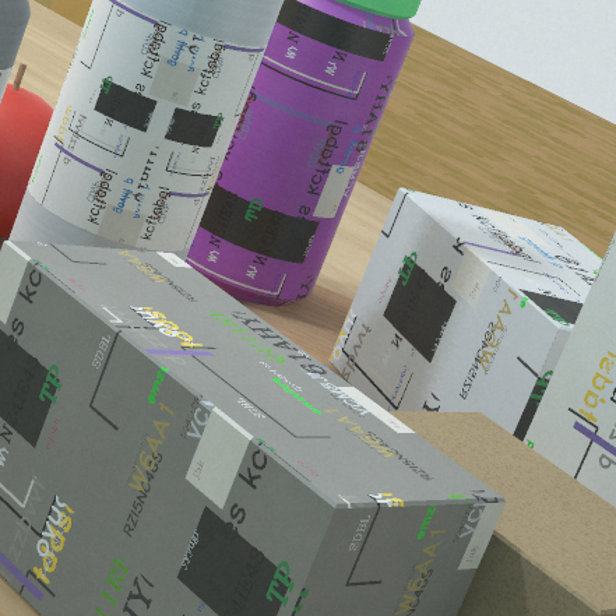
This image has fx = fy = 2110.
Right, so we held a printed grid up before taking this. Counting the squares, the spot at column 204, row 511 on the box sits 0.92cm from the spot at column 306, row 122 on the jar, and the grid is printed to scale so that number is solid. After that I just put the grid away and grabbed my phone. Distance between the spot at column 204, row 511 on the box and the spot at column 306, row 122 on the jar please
0.92cm can't be right. It looks like about 33.2cm.
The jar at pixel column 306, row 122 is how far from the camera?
approx. 79.7cm
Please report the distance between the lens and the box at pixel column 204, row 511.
approx. 48.8cm
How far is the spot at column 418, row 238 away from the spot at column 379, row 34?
approx. 8.6cm
